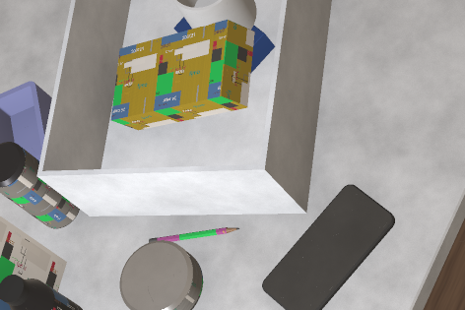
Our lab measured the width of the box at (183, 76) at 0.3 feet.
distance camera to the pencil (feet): 4.9
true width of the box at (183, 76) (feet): 0.3
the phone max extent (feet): 0.5
